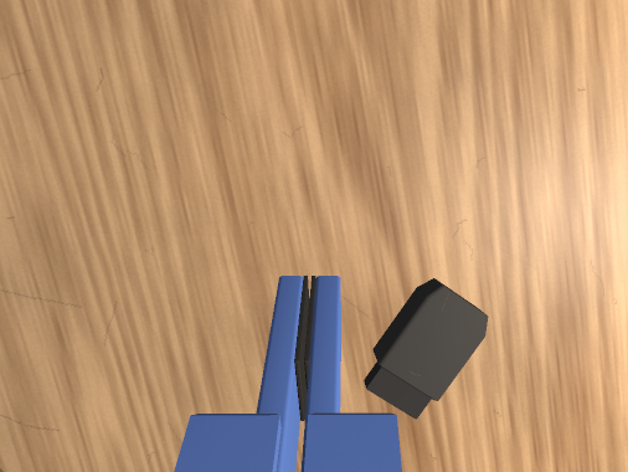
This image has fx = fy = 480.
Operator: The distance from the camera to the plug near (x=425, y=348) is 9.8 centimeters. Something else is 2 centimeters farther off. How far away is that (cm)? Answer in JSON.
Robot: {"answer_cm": 11.8}
